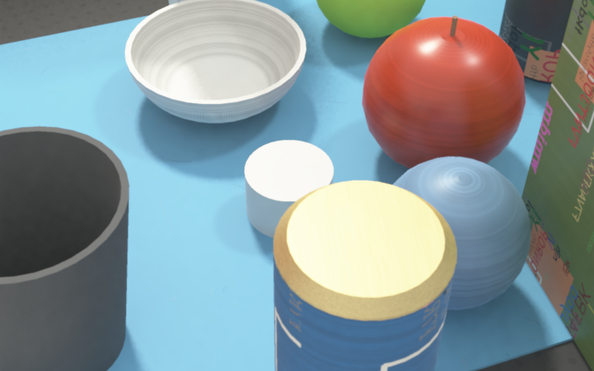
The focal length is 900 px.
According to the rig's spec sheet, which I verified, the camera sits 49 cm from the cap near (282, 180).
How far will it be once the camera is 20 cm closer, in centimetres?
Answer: 29 cm
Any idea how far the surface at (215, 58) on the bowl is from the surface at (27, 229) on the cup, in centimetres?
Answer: 21.5 cm
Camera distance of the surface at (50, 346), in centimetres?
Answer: 39.2 cm
